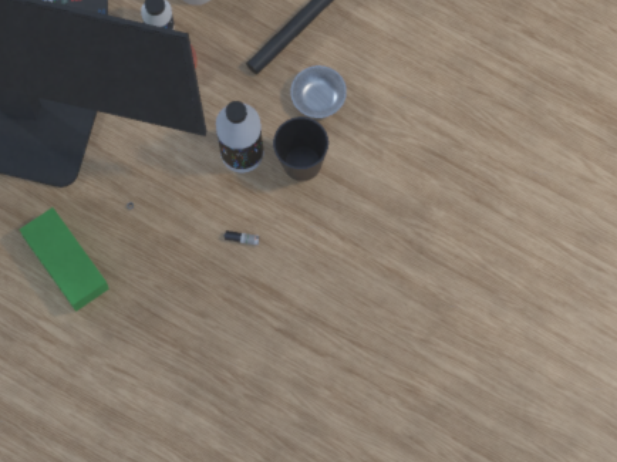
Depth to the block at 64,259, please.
339 cm
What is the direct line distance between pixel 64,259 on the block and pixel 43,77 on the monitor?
29 cm
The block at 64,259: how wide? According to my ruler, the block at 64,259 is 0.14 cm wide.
0.14 cm can't be right. It looks like about 6 cm.
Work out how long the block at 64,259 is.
15 cm
